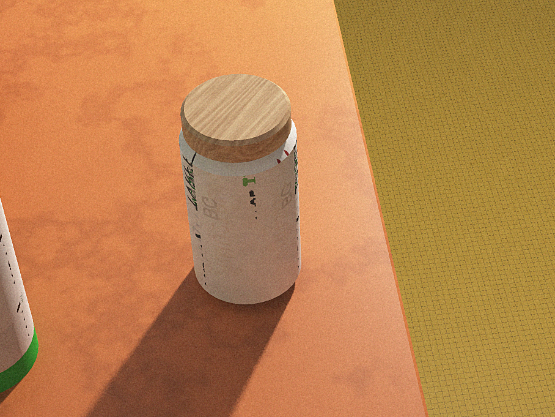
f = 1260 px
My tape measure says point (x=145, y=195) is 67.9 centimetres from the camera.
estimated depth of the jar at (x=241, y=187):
56 centimetres
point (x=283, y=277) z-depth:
61.2 centimetres
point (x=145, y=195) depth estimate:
67.9 centimetres
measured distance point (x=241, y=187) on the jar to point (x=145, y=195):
13.1 centimetres
